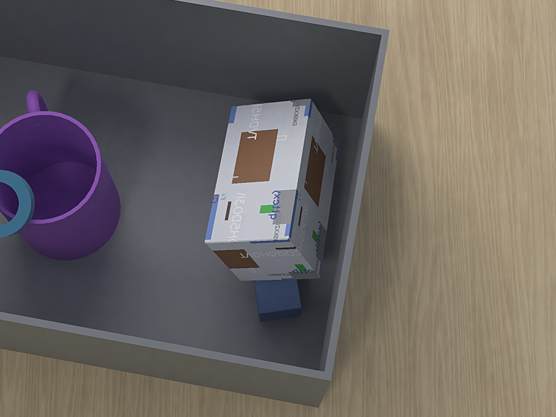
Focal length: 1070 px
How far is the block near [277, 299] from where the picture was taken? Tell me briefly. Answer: Around 862 mm.
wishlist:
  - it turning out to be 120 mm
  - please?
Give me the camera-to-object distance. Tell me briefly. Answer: I'd estimate 862 mm.
